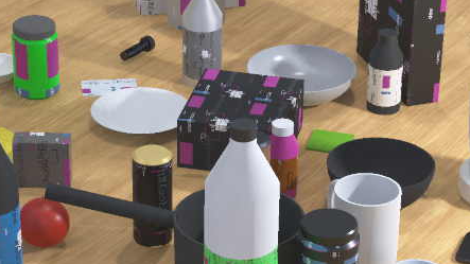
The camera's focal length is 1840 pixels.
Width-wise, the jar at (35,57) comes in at 0.07 m.
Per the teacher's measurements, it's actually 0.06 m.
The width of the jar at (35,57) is 0.06 m.
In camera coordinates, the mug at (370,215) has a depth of 2.12 m.
